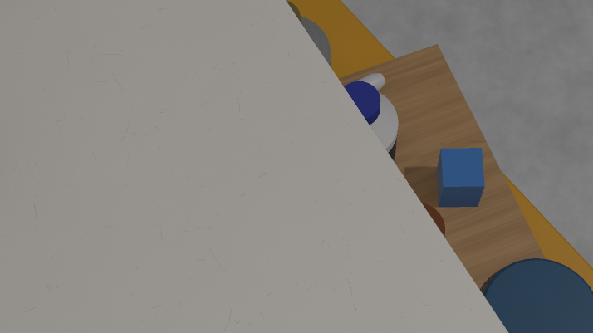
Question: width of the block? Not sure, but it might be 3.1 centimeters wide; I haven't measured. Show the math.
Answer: Distance ≈ 70.4 cm
Endpoints: (437, 178), (483, 176)
Span in pixels = √((483 − 437)² + (178 − 176)²) = 46 px
Focal length ≈ 930 px
Actual span = distance × span in pixels / focal length = 70.4 × 46 / 930 = 3.5 cm
